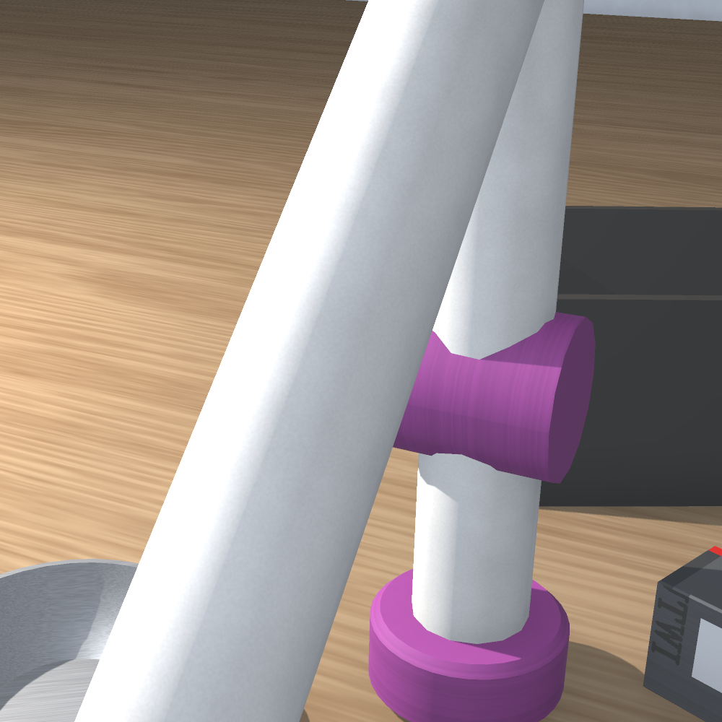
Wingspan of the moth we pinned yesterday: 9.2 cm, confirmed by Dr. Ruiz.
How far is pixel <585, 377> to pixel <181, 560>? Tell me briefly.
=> About 21.9 cm, straight-line.
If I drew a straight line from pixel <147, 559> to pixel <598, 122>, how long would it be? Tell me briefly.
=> Around 165.7 cm, point to point.
